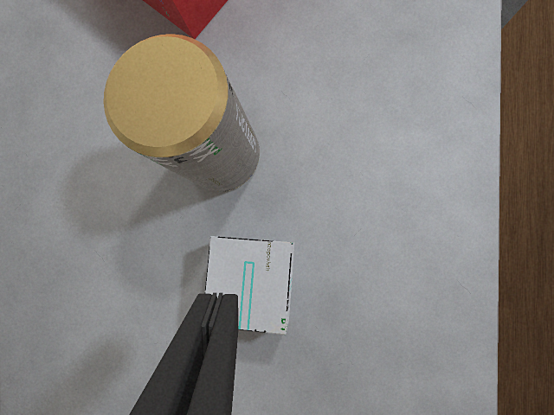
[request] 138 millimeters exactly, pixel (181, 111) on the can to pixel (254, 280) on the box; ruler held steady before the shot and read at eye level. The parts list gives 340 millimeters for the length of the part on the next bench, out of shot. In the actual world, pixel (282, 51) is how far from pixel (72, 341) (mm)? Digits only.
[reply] 348
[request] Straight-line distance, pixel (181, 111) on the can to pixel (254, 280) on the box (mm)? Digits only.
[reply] 138
